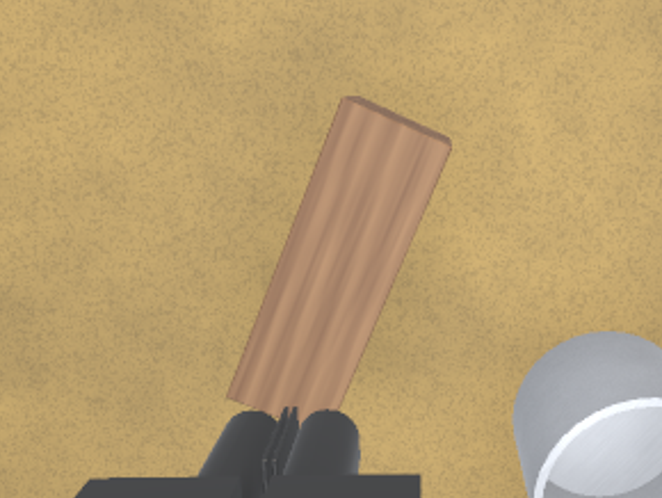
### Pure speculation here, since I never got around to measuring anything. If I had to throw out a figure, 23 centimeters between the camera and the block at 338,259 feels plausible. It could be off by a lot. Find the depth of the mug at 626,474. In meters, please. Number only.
0.334

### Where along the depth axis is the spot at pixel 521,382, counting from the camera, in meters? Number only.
0.337

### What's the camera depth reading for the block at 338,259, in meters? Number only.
0.277

